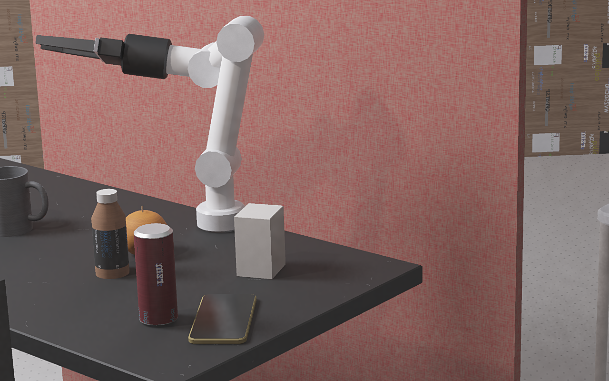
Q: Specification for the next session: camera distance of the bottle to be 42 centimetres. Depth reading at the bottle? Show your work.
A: Actual size ≈ 5.0 cm
Edge pixels: (93, 235), (126, 232)
Size in the image = √((126 − 93)² + (235 − 232)²) = 33 px
Focal length ≈ 1440 px
Depth = focal length × actual size / size in the image = 1440 × 5.0 / 33 = 218.2 cm
